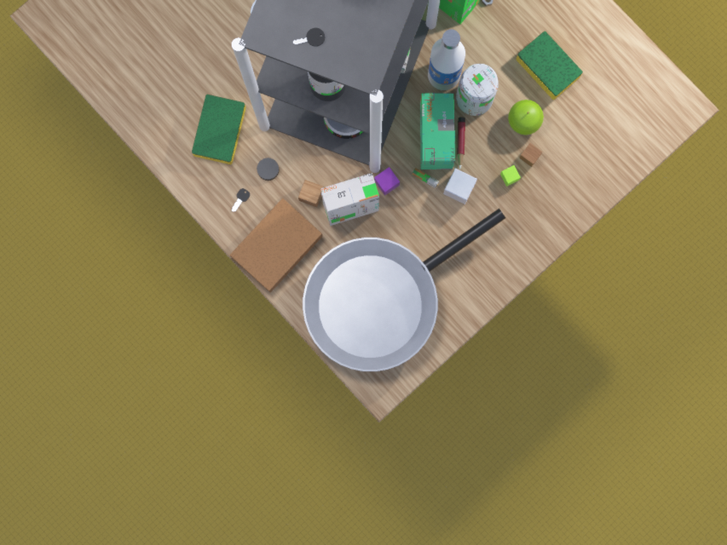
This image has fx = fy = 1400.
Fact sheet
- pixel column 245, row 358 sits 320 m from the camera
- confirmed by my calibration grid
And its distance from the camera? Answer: Roughly 325 cm. The 320 m figure must have the wrong number or unit.
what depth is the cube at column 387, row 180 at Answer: Looks like 252 cm.
